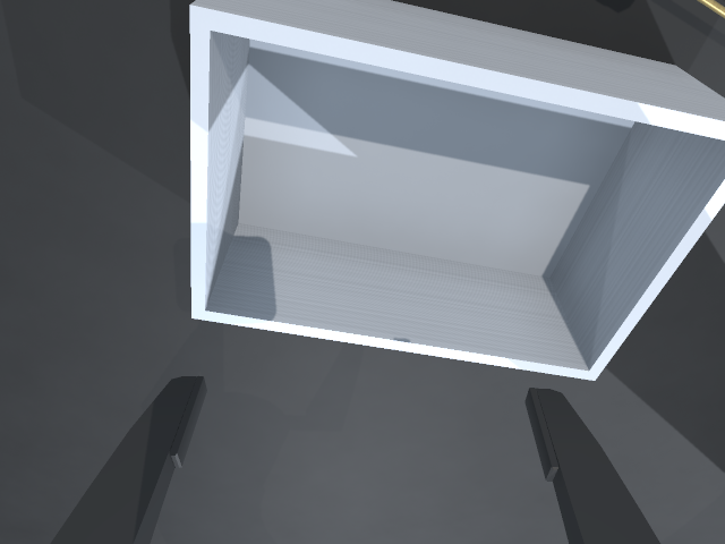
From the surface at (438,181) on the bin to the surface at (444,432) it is 9 inches.
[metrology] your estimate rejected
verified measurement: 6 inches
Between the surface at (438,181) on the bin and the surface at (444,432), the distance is 6 inches.
